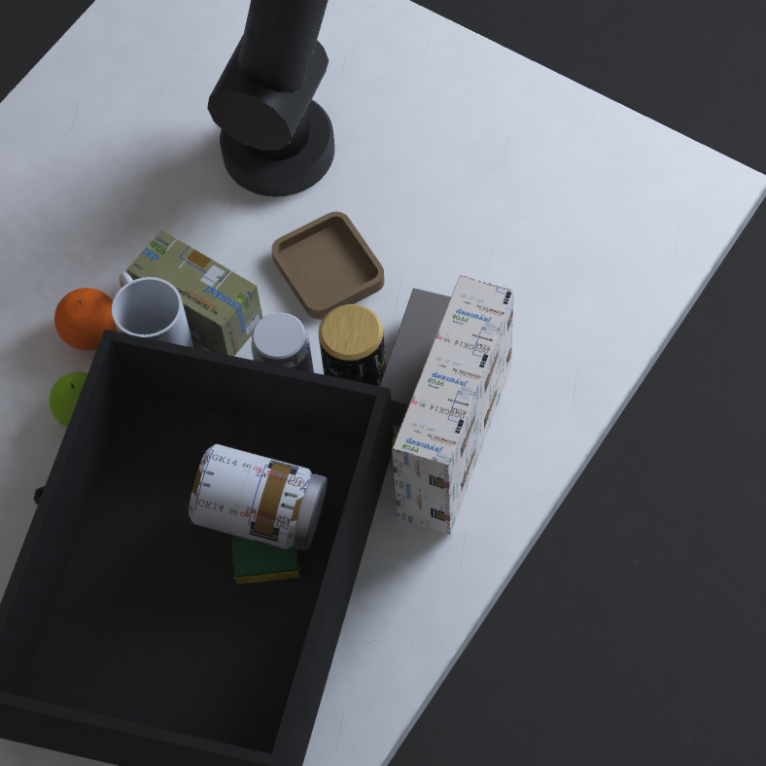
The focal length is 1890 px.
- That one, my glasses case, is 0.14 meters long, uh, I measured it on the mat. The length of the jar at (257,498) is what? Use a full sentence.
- The span of the jar at (257,498) along its longest direction is 0.13 meters.
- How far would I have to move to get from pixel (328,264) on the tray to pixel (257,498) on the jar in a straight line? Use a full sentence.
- Between pixel (328,264) on the tray and pixel (257,498) on the jar, the distance is 0.36 meters.
